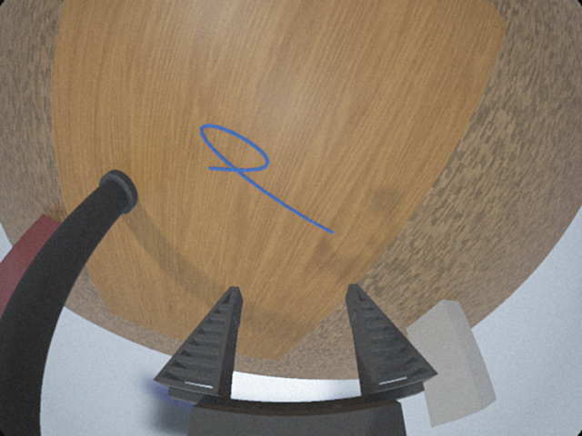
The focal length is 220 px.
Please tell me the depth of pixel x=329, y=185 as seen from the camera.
34.6 centimetres
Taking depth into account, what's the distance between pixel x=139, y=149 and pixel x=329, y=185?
32 centimetres
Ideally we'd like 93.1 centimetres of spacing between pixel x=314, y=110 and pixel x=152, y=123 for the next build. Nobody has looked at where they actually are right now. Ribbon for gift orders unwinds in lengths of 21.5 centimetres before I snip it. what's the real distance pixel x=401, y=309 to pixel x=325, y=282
219.1 centimetres
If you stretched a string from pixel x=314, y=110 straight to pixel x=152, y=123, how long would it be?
24.3 centimetres
